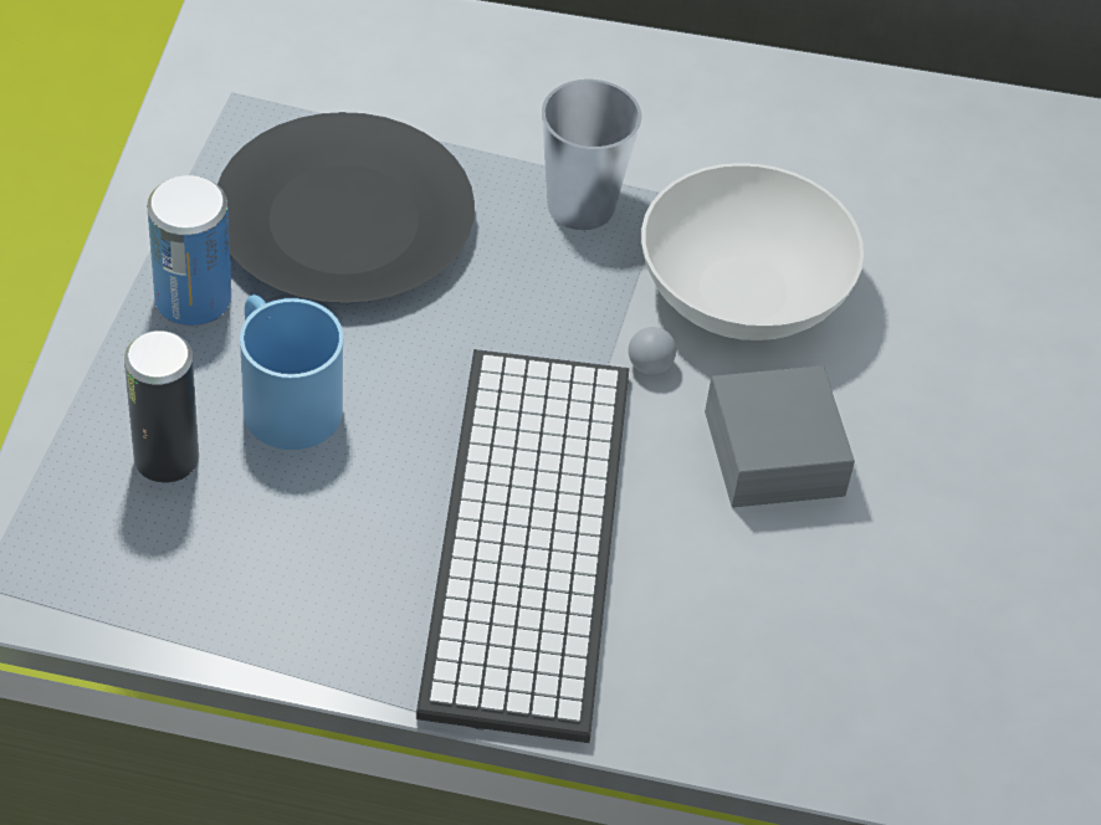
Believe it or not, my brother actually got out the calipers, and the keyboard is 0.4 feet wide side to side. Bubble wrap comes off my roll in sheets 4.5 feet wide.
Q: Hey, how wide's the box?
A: 0.3 feet wide.
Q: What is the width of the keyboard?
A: 0.4 feet
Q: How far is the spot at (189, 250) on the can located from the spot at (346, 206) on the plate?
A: It comes to 0.7 feet.
